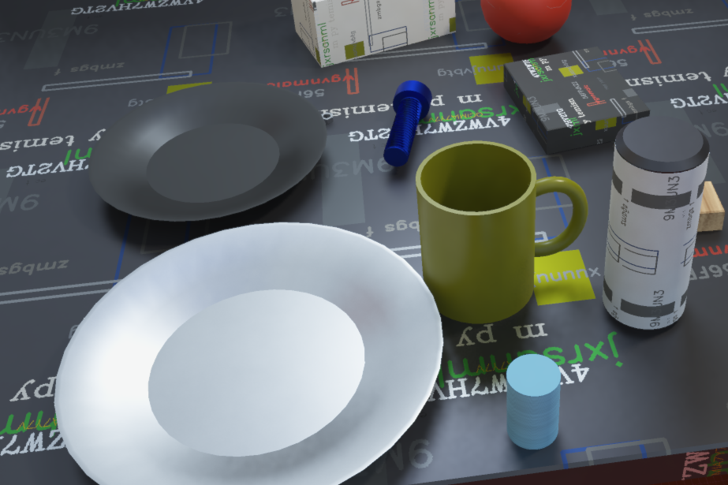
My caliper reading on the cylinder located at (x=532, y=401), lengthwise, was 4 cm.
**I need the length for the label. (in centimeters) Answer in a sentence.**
It's 4 cm.

